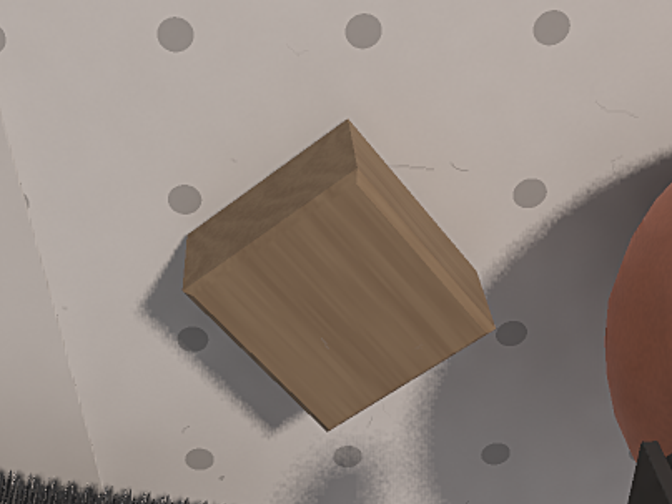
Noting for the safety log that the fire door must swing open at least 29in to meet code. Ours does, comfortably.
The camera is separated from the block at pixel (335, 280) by 6.1in.
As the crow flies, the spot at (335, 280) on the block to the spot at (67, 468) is 2.7in.
